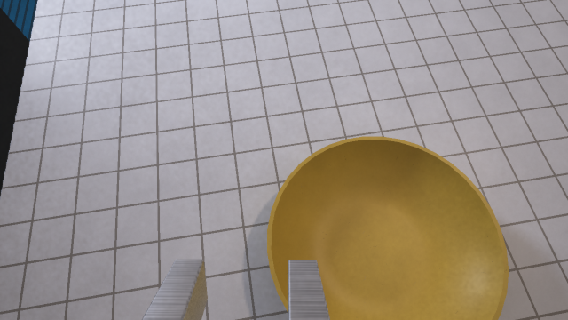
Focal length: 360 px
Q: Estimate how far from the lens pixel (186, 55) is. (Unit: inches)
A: 14.3 inches
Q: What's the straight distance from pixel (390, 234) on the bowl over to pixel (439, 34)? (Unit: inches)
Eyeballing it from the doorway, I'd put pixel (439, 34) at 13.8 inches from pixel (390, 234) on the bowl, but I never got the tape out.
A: 9 inches
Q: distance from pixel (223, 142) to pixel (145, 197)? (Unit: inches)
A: 3.2 inches
